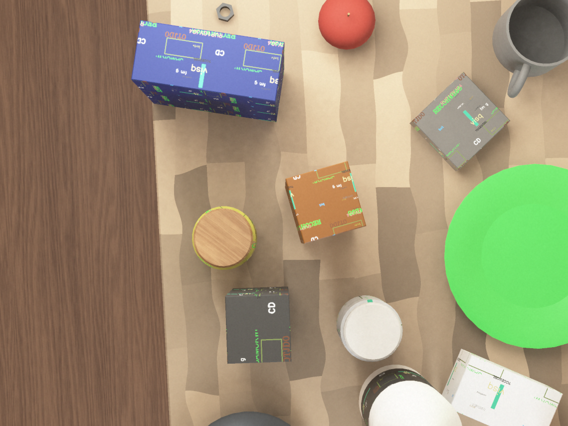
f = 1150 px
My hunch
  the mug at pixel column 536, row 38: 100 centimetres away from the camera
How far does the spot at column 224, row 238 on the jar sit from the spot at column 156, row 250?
75.3 centimetres
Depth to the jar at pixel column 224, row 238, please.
127.4 centimetres
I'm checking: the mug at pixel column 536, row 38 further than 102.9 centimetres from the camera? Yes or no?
yes
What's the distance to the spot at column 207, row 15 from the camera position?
138 centimetres
